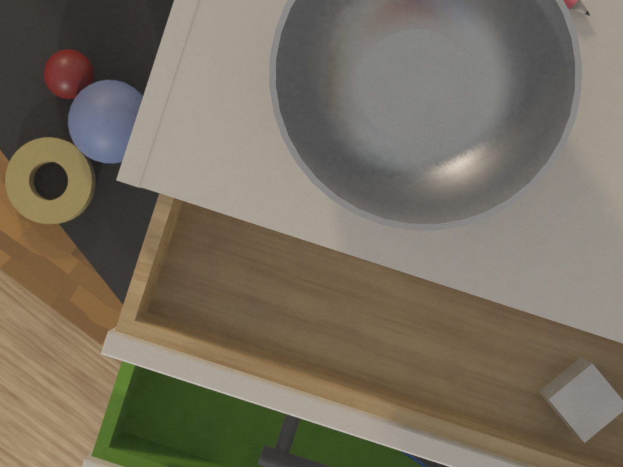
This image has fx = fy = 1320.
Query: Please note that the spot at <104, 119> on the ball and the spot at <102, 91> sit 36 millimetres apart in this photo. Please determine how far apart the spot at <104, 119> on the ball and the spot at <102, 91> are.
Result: 36 millimetres
